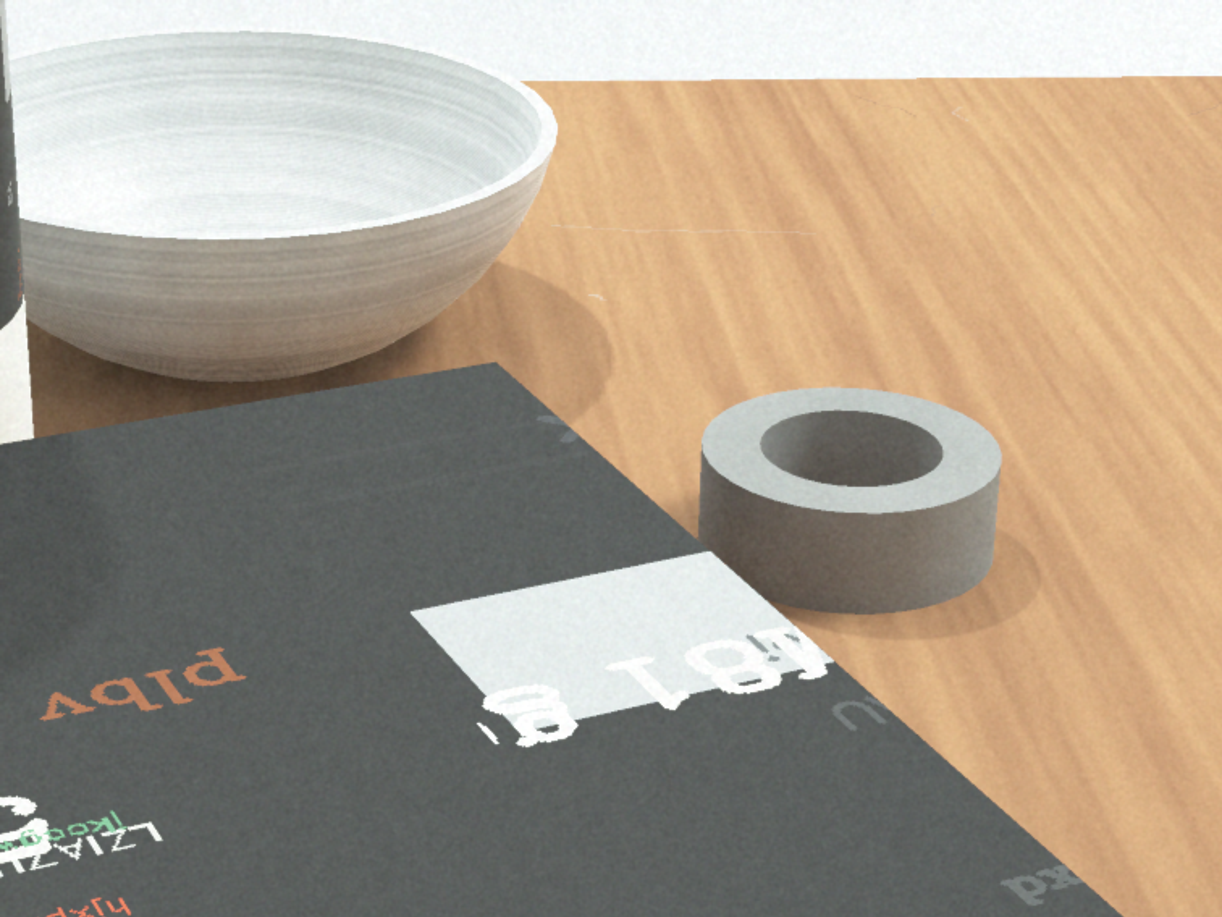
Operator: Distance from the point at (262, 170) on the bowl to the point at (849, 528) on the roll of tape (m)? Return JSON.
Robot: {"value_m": 0.203}
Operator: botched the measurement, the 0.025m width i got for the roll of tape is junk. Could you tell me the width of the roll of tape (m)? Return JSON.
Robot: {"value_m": 0.051}
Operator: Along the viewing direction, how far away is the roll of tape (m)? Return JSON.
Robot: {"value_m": 0.514}
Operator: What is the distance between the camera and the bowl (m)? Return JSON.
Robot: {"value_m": 0.657}
